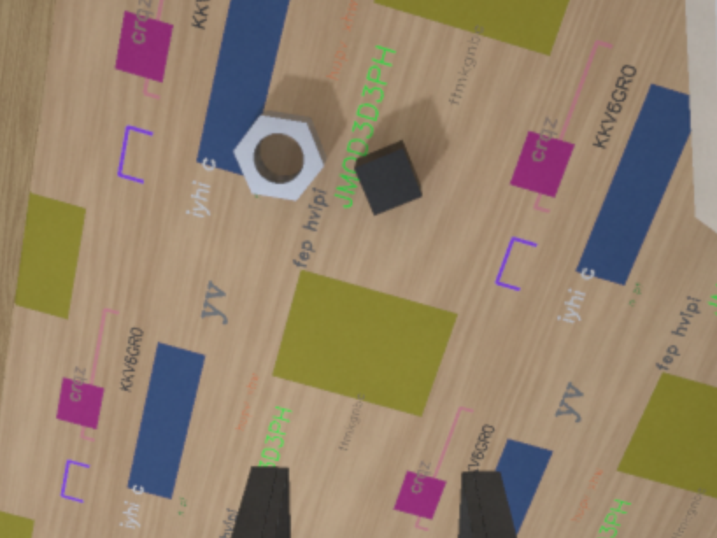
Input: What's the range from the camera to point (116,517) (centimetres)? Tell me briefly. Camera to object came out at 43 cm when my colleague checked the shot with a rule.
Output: No need to estimate: it's 43 cm.
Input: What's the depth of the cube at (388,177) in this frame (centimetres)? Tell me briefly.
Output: That's 34 cm.
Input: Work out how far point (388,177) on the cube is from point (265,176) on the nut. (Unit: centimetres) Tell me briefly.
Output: 5.5 cm
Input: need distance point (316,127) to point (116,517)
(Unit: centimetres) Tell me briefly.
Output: 24.1 cm
